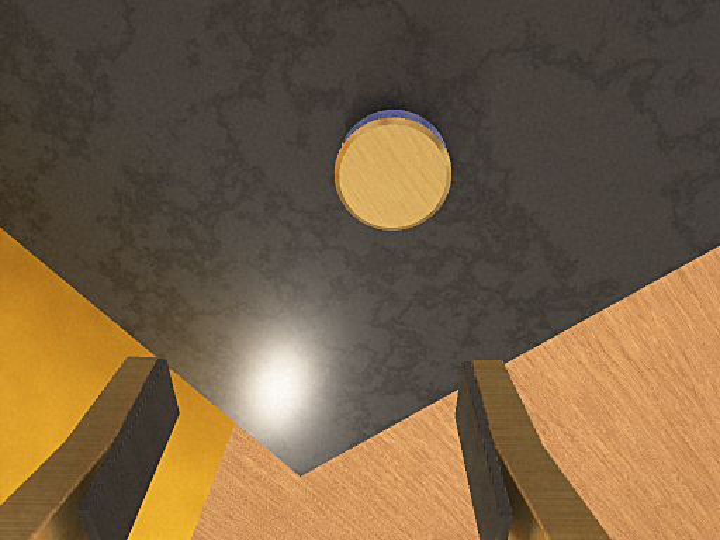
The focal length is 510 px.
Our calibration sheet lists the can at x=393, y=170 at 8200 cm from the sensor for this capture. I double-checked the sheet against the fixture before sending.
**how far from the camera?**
8200 cm can't be right. It looks like about 36.6 cm.

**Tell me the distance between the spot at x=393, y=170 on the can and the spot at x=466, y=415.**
Around 27.9 cm, point to point.

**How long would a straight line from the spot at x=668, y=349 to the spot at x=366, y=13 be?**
My estimate is 144.1 cm.

